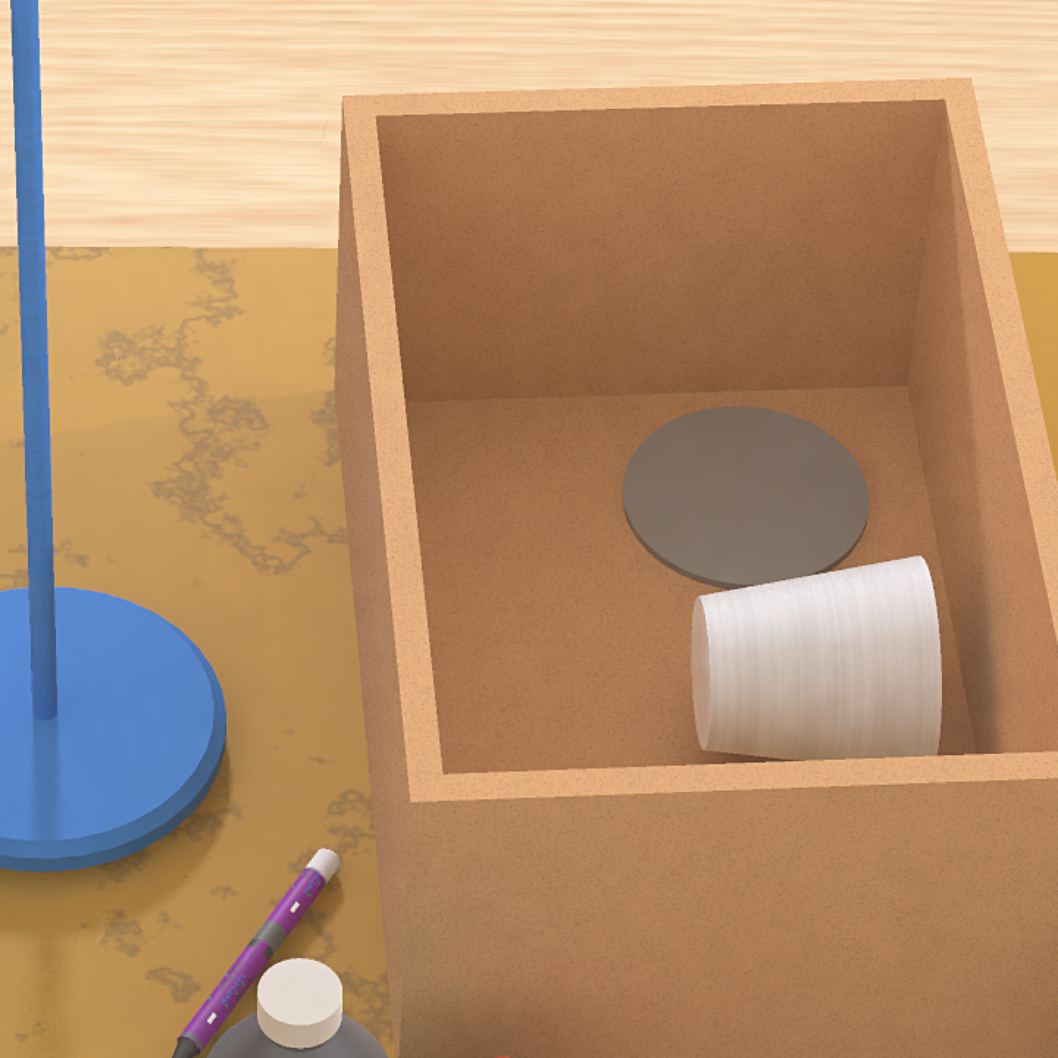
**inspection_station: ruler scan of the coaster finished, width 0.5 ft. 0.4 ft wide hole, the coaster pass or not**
no

